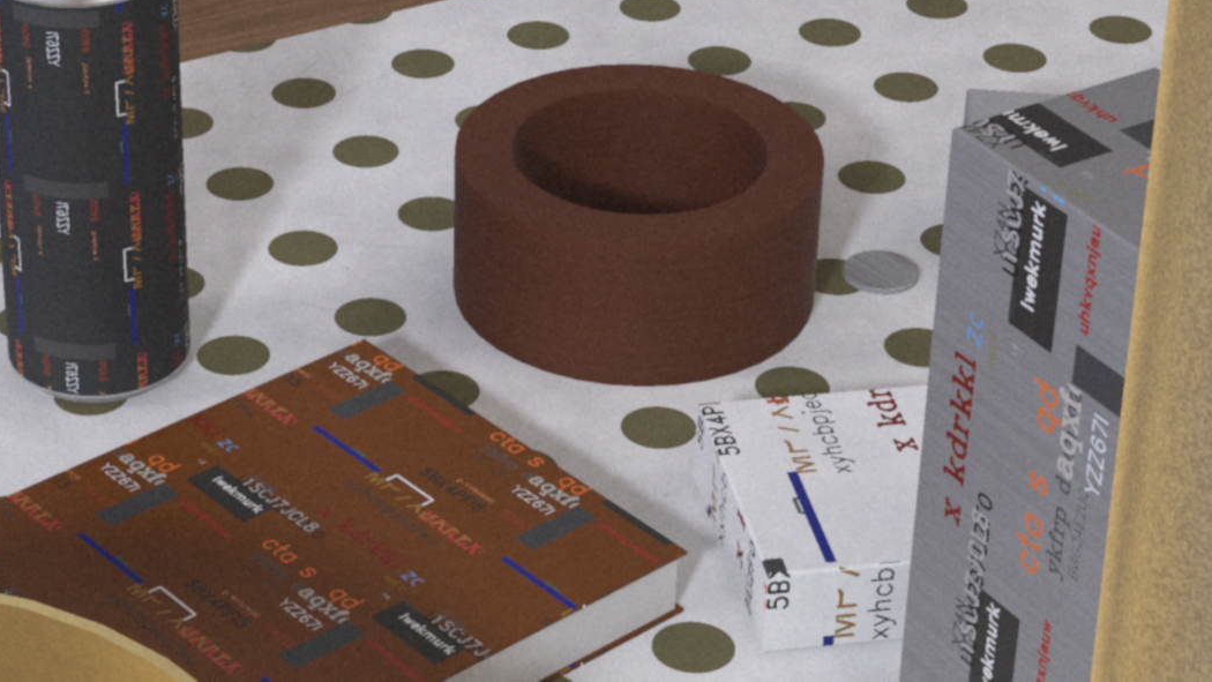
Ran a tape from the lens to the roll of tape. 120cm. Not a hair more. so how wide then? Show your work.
Depth = 120.0 cm (given)
Edges: (454, 219), (818, 230)
Size in the image = sqrt((818 - 454)^2 + (230 - 219)^2) = 364 px
Focal length ≈ 3360 px
Actual size = depth * size in the image / focal length = 120.0 * 364 / 3360 = 13.0 cm
